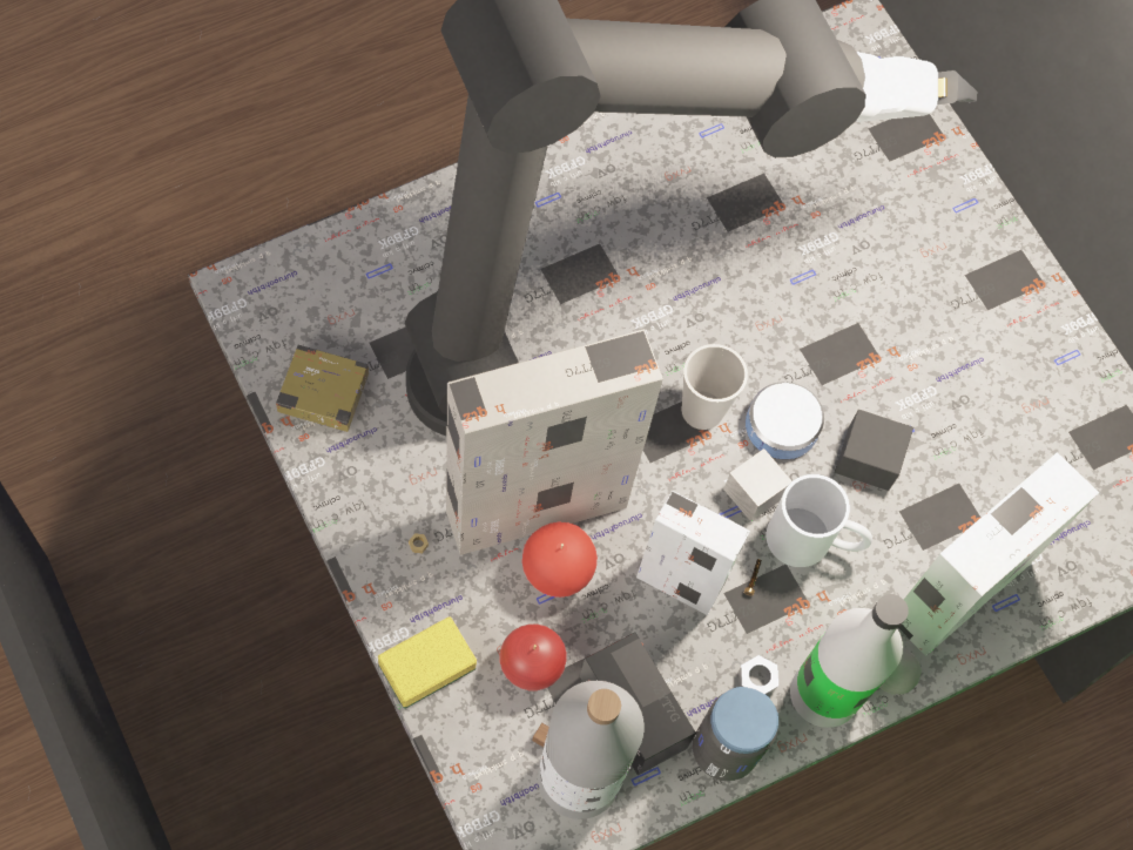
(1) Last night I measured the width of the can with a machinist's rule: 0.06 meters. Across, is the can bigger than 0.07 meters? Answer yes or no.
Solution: No.
